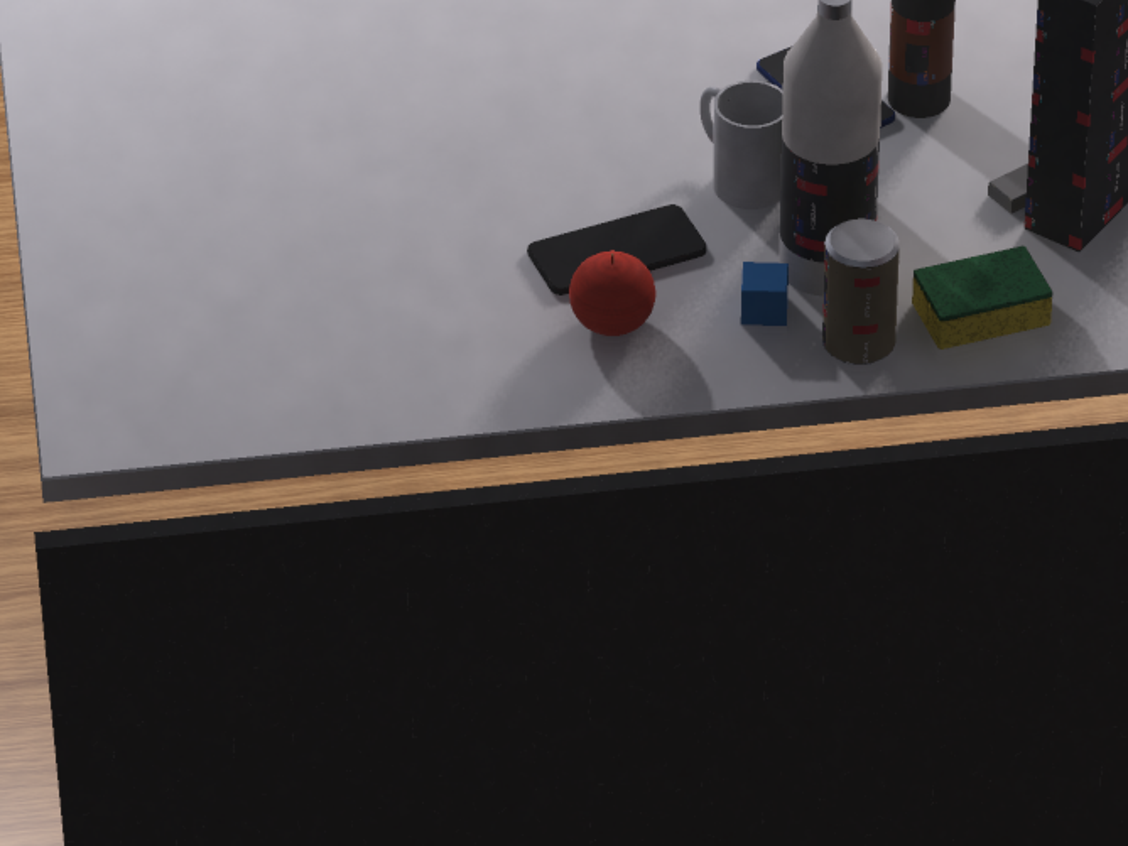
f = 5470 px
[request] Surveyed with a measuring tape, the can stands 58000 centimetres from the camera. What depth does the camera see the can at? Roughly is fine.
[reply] Roughly 484 centimetres. The 58000 centimetres figure must have the wrong number or unit.
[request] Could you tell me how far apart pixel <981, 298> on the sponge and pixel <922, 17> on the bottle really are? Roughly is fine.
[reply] 32 centimetres
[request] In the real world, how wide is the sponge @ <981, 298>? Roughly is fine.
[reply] 8 centimetres
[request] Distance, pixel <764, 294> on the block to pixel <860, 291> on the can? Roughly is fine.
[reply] 11 centimetres
